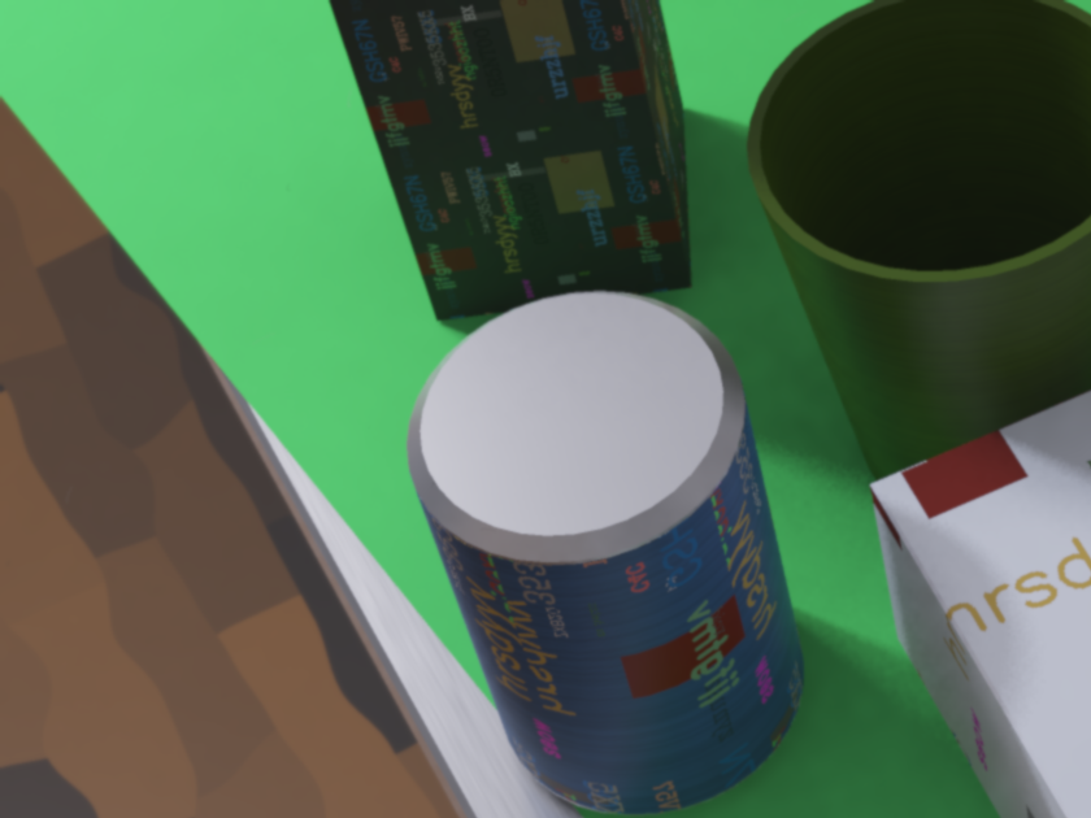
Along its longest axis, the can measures 4.9 in.
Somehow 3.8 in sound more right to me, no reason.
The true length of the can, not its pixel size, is 4.9 in.
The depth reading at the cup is 30.2 in.
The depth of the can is 25.4 in.
